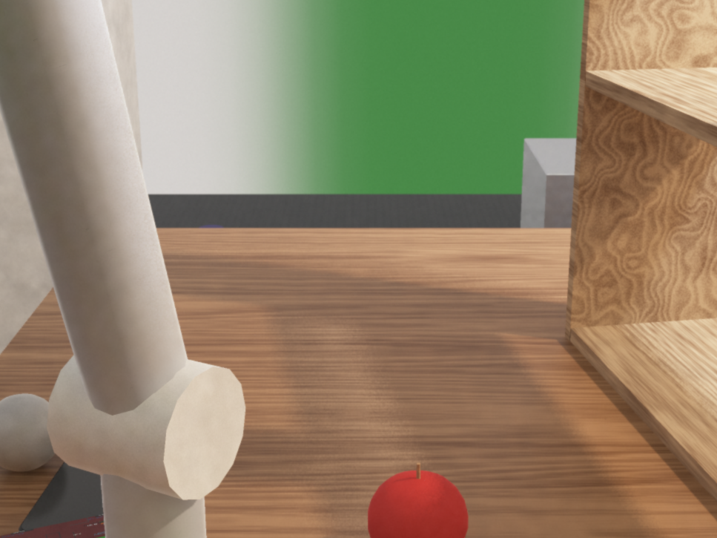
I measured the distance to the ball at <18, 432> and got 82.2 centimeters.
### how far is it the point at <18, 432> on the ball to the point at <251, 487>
approx. 17.1 centimeters

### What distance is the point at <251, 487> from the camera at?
approx. 82.7 centimeters

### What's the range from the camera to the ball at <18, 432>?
82.2 centimeters

